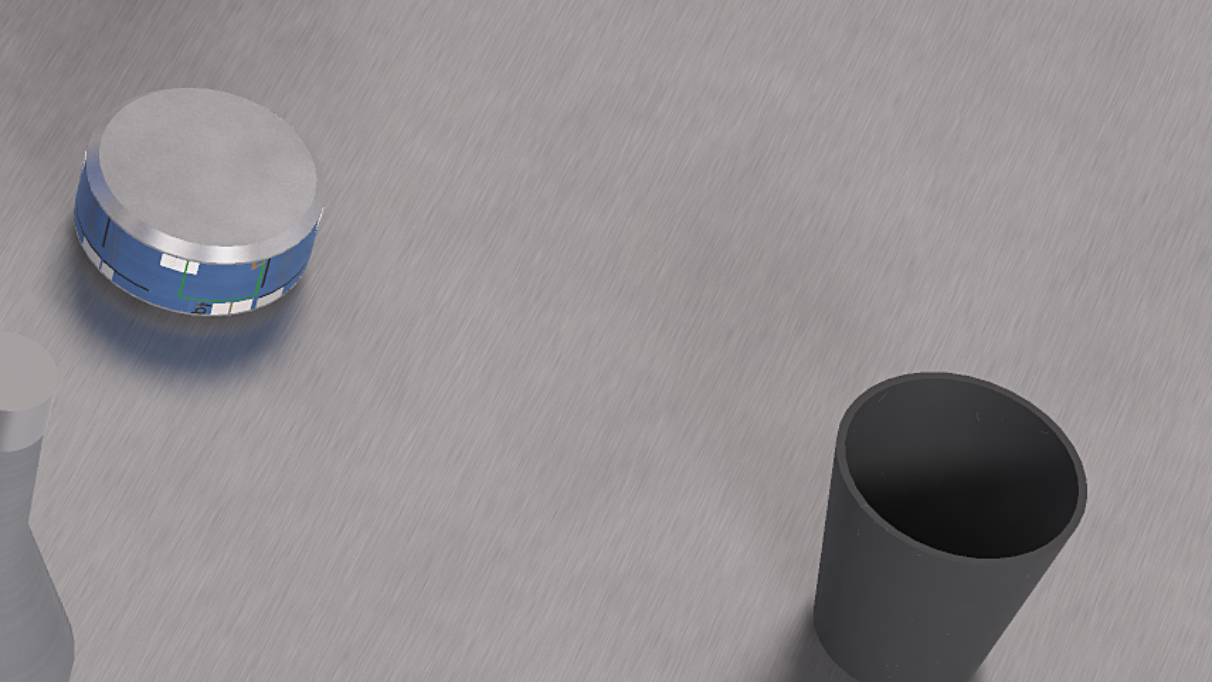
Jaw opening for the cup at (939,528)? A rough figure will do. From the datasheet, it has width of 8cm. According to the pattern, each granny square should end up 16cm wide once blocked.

8cm

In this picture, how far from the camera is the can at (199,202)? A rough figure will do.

Roughly 225cm

